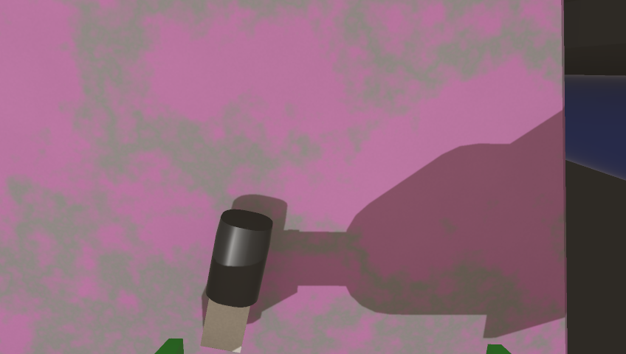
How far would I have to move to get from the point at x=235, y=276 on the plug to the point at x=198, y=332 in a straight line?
38 millimetres
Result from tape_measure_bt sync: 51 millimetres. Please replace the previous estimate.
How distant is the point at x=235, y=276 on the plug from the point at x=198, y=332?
51 millimetres
